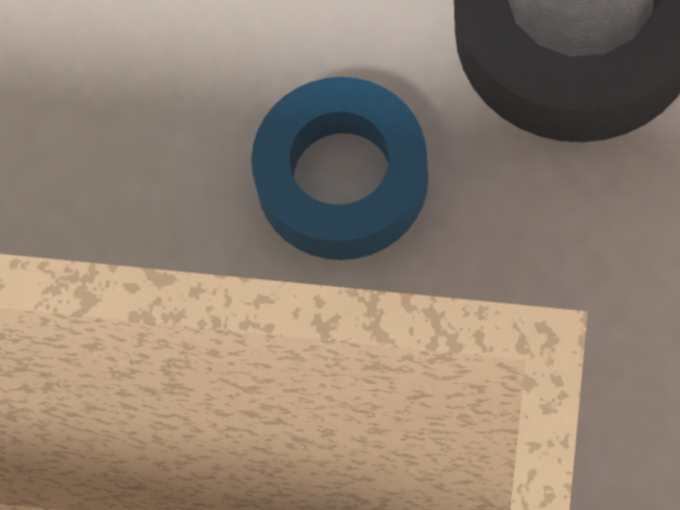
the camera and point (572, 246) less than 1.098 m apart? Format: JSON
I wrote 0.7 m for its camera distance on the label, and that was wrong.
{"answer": true}
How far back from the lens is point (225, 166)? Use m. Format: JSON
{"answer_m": 0.796}
